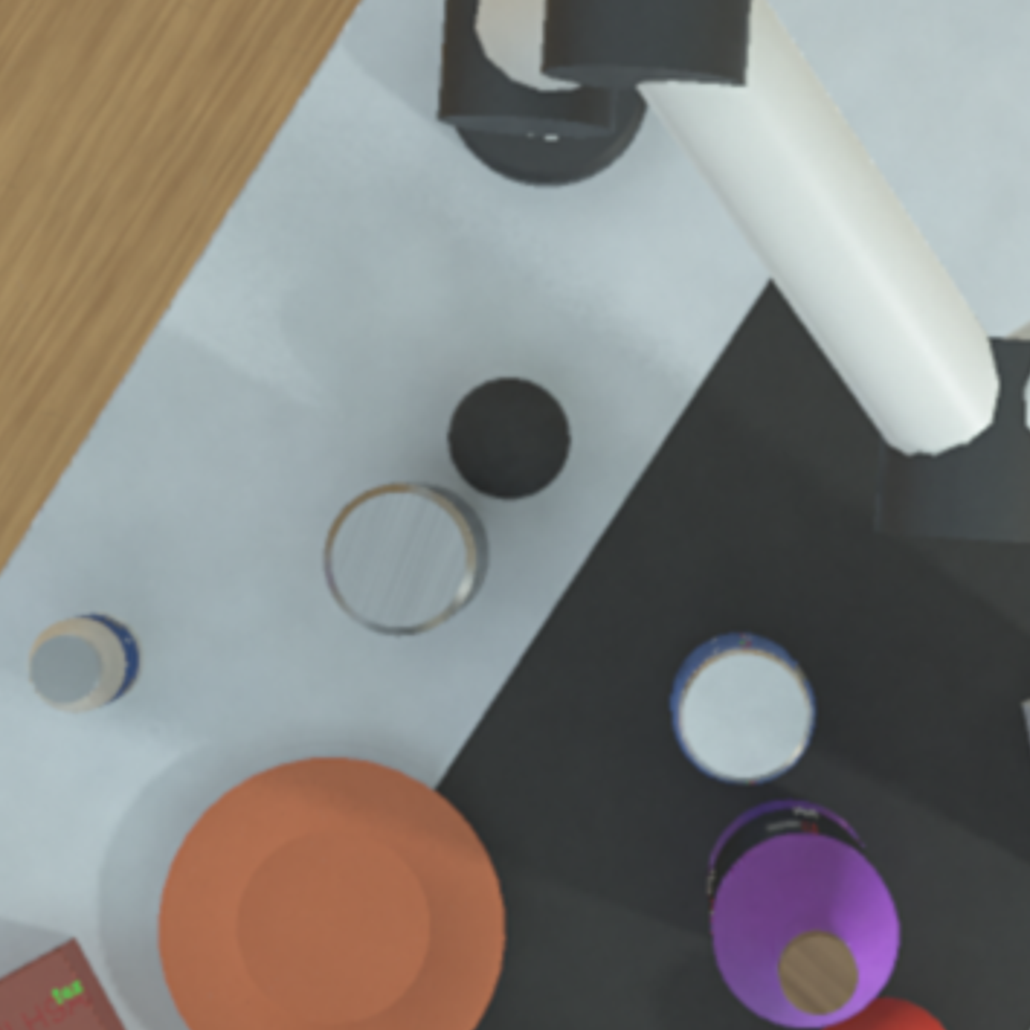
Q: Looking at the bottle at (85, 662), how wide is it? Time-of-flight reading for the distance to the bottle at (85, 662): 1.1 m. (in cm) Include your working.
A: Depth ~ 110.0 cm (from the question)
Opposite edges: (71, 618), (100, 706)
Apparent span = sqrt((100 - 71)**2 + (706 - 618)**2) = 93 px
Focal length ~ 3390 px
True span = depth * apparent span / focal length = 110.0 * 93 / 3390 = 3.0 cm
